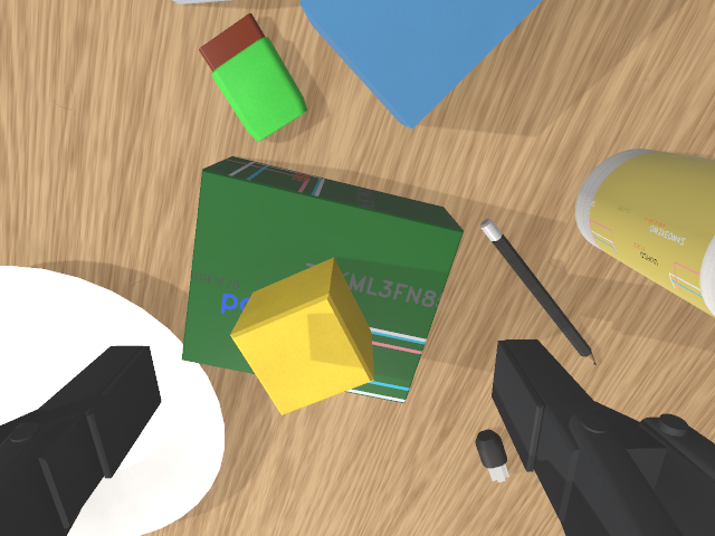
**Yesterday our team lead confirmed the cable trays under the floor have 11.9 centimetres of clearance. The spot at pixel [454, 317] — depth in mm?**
252 mm

